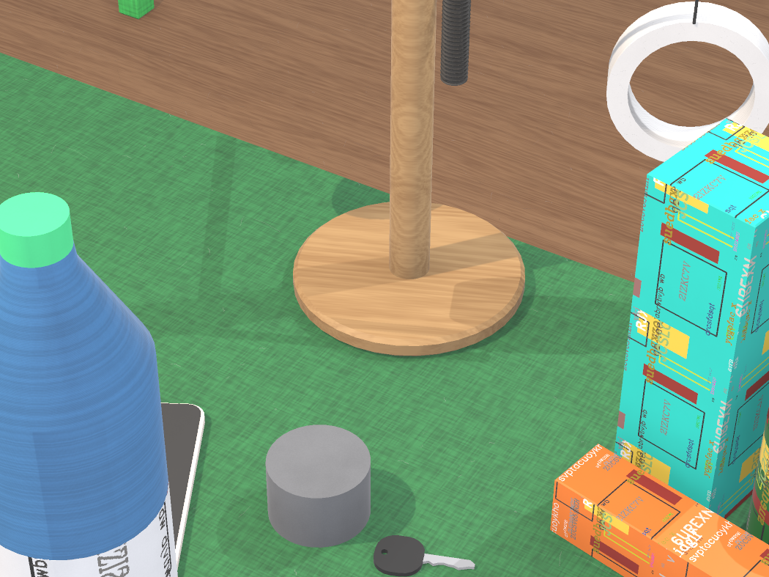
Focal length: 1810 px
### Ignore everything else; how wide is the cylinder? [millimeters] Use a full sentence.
Measured across, the cylinder comes to 57 mm.

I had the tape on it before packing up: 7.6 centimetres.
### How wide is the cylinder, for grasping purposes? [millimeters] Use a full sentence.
The cylinder measures 76 mm across.

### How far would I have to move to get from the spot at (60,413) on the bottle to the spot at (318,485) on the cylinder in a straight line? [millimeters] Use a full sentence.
The vector from the spot at (60,413) on the bottle to the spot at (318,485) on the cylinder has a length of 363 mm.

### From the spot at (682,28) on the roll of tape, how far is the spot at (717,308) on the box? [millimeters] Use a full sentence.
Going straight from the spot at (682,28) on the roll of tape to the spot at (717,308) on the box covers 277 mm.

